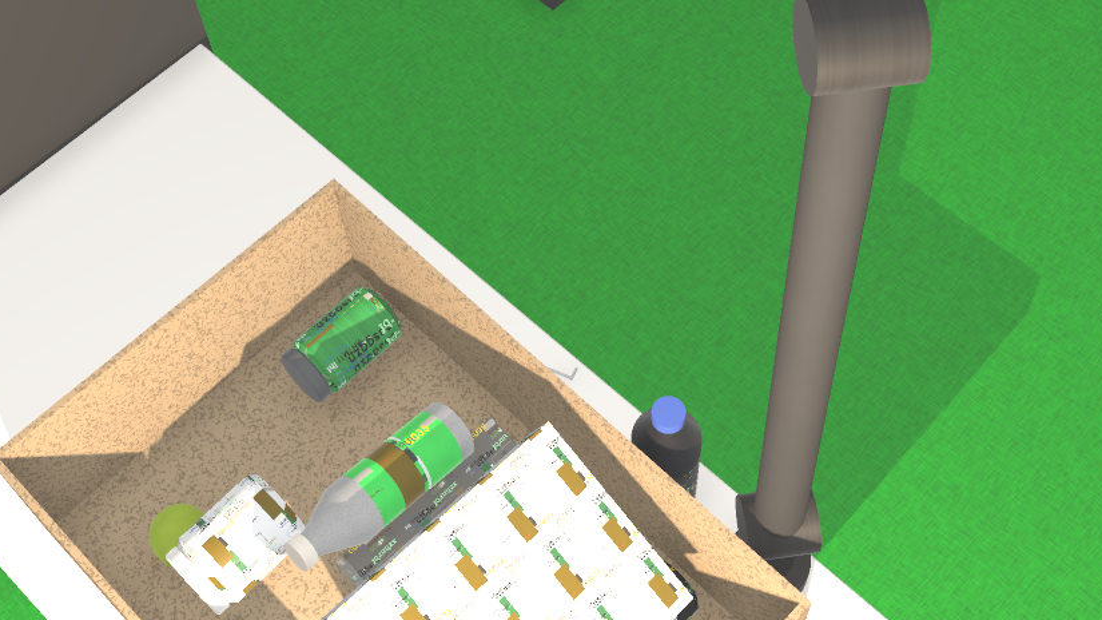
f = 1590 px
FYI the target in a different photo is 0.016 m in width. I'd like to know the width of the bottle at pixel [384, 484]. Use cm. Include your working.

Distance from the camera ≈ 137.9 cm
Opposite edges: (356, 465), (397, 516)
Size in the image = √((397 - 356)² + (516 - 465)²) = 65 px
Physical size = distance from the camera × size in the image / focal length = 137.9 × 65 / 1590 = 5.6 cm
